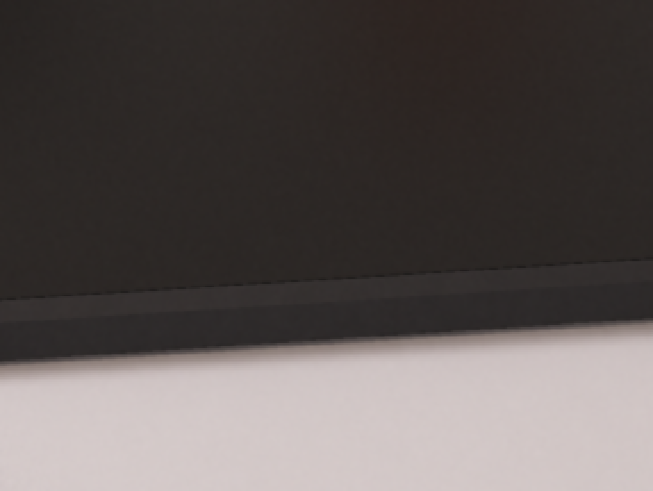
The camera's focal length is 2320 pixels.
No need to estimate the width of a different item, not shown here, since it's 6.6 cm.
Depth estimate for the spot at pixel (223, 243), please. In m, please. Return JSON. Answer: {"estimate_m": 0.26}
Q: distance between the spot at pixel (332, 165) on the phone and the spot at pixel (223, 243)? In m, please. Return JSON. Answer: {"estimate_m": 0.02}
